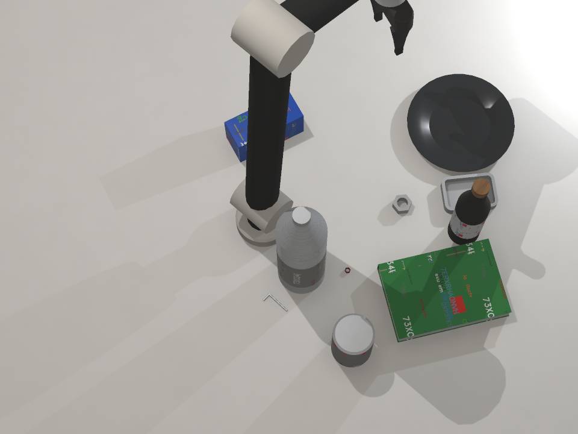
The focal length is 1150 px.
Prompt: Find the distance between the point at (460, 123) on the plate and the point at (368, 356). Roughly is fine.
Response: 51 centimetres.

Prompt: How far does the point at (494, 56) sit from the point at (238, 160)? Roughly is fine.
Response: 55 centimetres.

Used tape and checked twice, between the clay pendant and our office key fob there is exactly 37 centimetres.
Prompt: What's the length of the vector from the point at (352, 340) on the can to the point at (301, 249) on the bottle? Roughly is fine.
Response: 20 centimetres.

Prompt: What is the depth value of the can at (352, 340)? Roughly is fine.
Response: 199 centimetres.

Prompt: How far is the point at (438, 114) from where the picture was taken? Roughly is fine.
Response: 224 centimetres.

